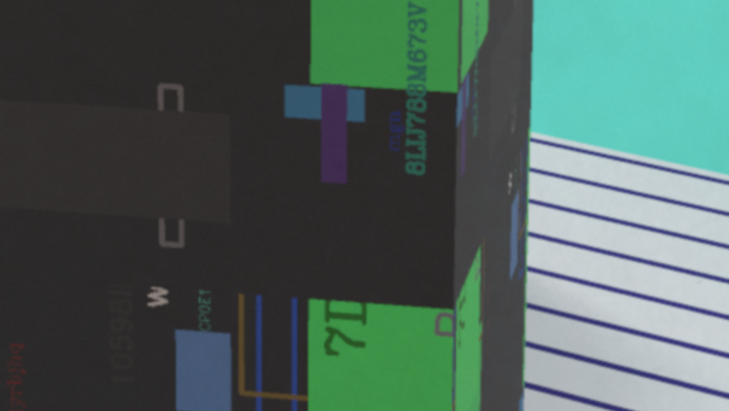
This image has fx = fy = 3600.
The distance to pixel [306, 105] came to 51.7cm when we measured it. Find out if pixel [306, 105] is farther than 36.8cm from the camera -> Yes.
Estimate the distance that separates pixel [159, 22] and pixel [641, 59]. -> 71.8cm.
